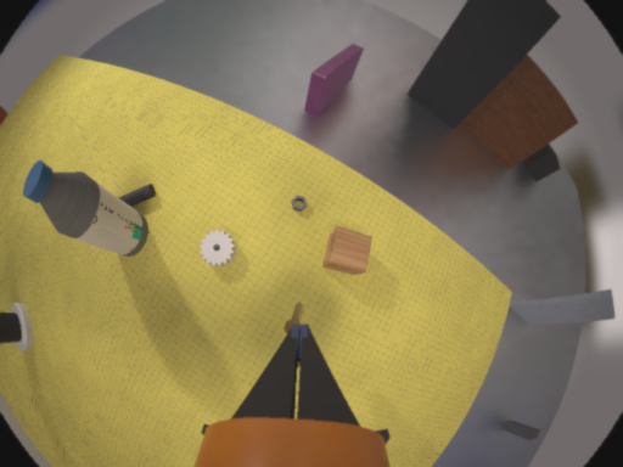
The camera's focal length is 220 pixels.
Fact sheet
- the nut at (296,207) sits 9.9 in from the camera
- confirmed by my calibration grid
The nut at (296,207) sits 9.9 in from the camera.
